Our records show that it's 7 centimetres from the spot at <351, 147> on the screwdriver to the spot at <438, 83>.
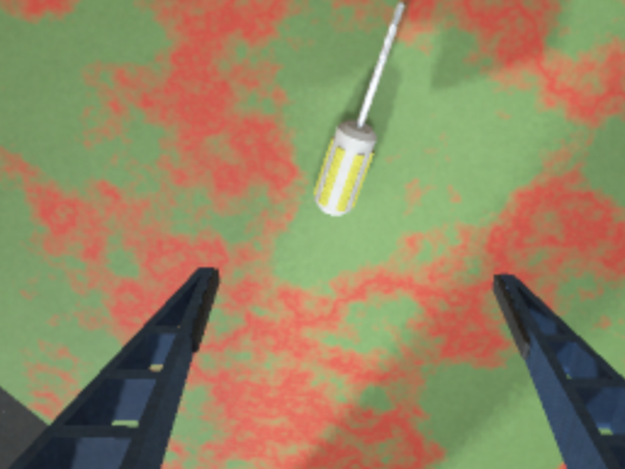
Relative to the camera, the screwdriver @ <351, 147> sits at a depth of 33 centimetres.
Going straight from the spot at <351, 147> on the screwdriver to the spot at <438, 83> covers 7 centimetres.
